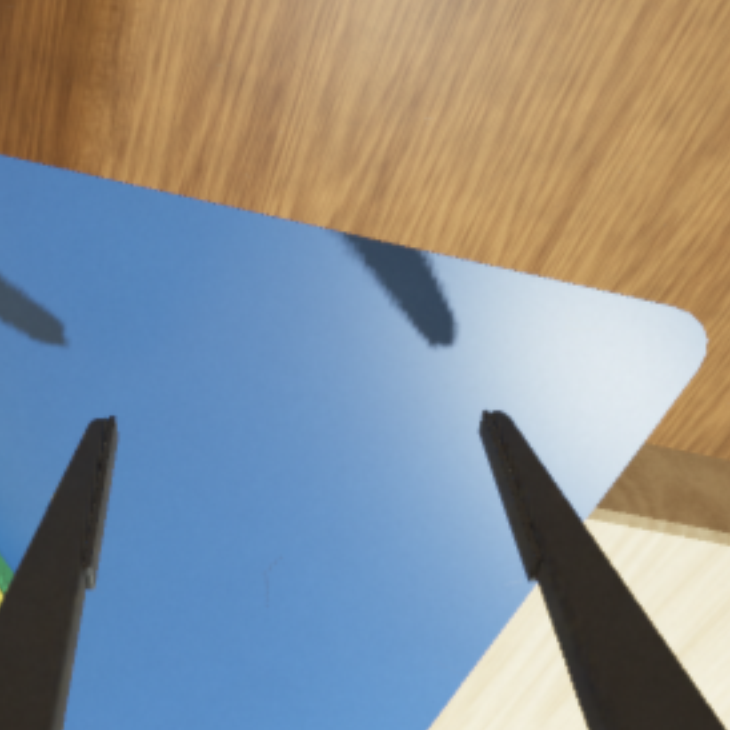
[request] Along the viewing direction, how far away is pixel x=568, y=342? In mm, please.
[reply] 169
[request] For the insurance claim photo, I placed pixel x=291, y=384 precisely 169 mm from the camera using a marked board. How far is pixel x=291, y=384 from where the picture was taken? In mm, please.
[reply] 169
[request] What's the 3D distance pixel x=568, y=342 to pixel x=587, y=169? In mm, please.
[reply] 846
